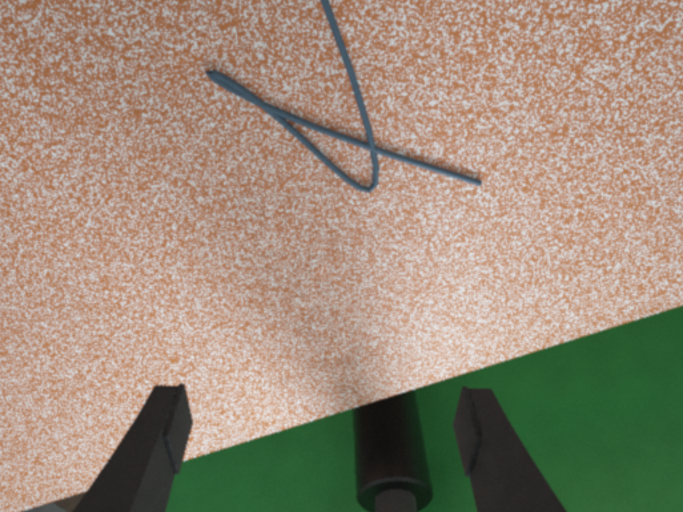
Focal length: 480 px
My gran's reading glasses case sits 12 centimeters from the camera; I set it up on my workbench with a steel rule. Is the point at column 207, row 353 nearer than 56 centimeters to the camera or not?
yes
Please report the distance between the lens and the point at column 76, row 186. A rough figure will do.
Roughly 33 centimeters from the viewpoint.
